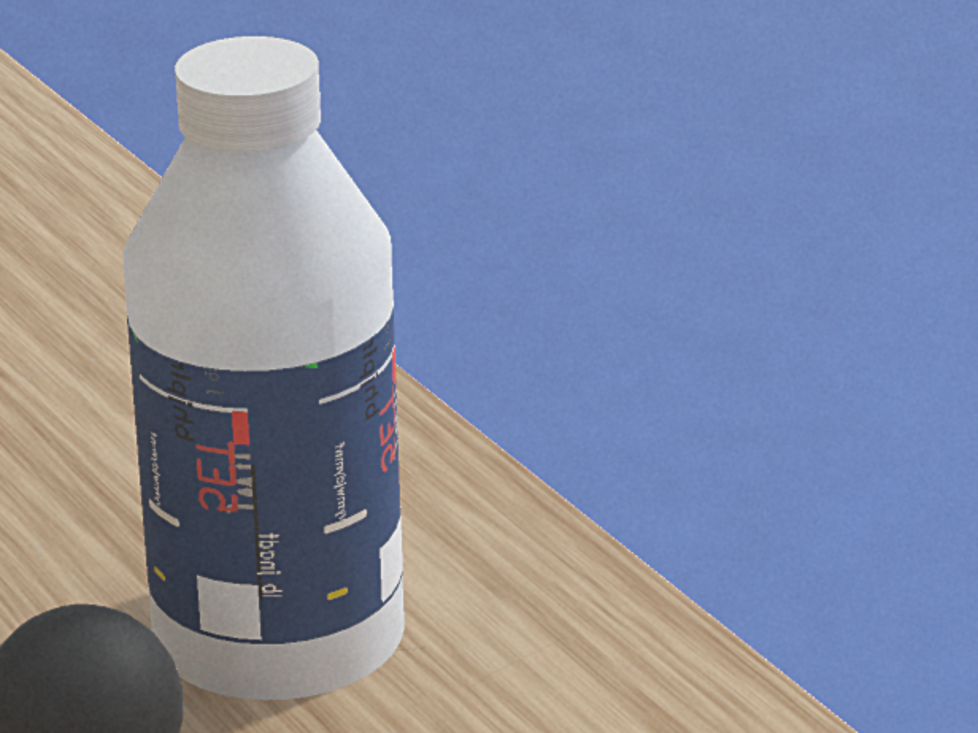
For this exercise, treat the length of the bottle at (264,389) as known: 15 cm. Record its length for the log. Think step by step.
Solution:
Physical span = 15.0 cm (from the question)
So the length is 15.0 cm.
